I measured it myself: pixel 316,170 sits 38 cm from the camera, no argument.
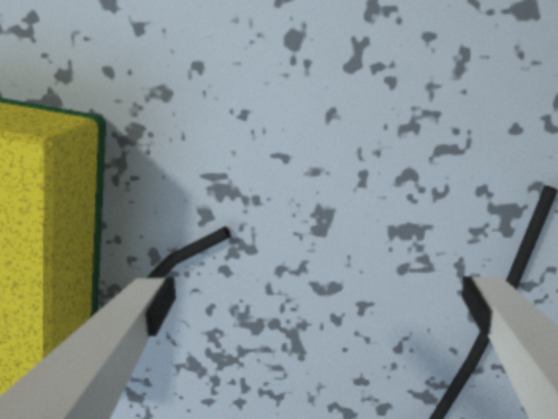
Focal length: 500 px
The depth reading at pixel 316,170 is 38 cm.
